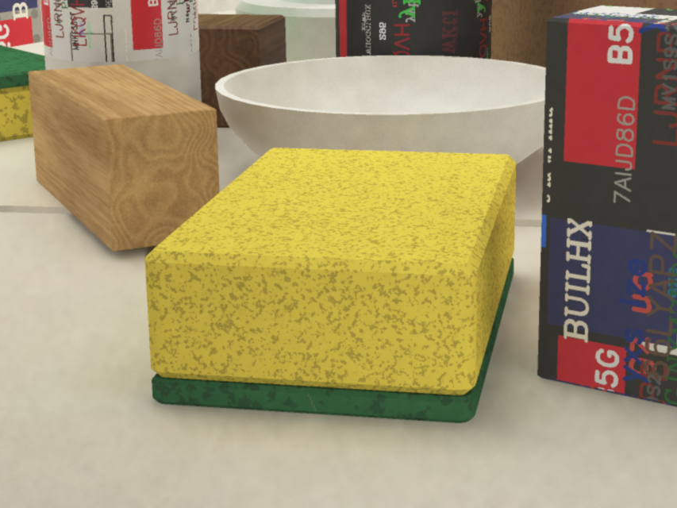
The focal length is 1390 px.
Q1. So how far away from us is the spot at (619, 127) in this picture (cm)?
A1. Maybe 29.4 centimetres.

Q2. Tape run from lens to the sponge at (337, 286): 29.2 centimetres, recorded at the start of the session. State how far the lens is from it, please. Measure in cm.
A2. Based on your figure, 29.2 centimetres.

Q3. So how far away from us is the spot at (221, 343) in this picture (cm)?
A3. The depth is 30.1 centimetres.

